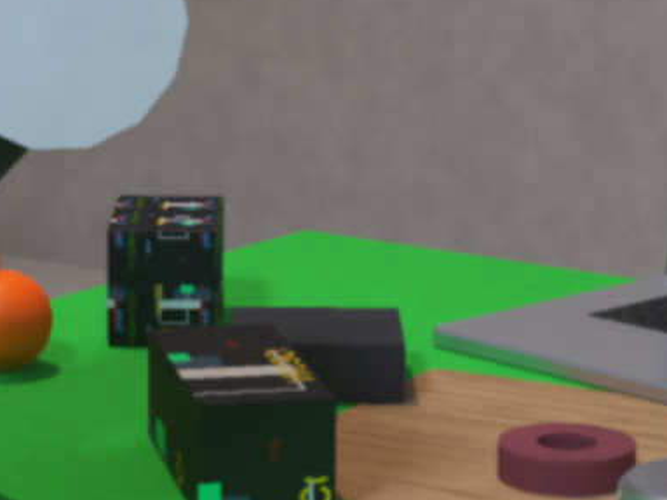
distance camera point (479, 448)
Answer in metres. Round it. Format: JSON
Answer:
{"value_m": 1.4}
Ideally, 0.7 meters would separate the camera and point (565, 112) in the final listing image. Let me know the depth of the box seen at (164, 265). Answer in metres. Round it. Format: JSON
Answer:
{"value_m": 1.6}
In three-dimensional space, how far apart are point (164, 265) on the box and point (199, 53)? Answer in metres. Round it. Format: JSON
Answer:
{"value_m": 3.2}
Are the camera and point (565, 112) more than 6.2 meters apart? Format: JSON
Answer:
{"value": false}
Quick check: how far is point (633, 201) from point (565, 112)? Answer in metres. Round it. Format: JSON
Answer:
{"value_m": 0.2}
